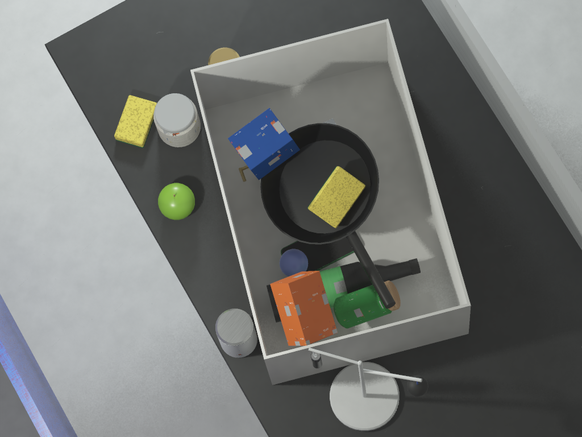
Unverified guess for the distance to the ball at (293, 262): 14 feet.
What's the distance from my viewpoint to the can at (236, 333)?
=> 13.3 feet.
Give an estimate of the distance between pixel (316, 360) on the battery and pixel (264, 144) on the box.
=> 1.5 feet.
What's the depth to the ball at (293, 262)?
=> 13.5 feet.
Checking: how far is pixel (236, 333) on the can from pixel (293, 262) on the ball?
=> 0.6 feet.
